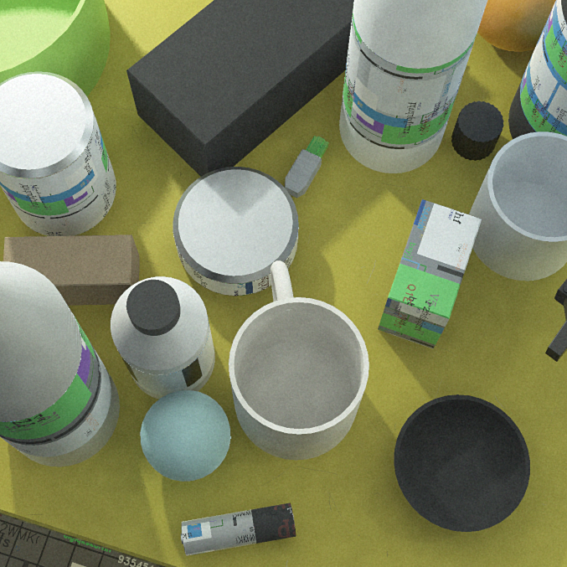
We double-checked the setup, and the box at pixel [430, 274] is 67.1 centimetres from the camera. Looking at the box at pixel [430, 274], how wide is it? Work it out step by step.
Depth = 67.1 cm, as given
Edge pixels: (400, 264), (460, 285)
Apparent size = sqrt((460 - 400)^2 + (285 - 264)^2) = 64 px
Focal length ≈ 1080 px
True size = depth * apparent size / focal length = 67.1 * 64 / 1080 = 4.0 cm
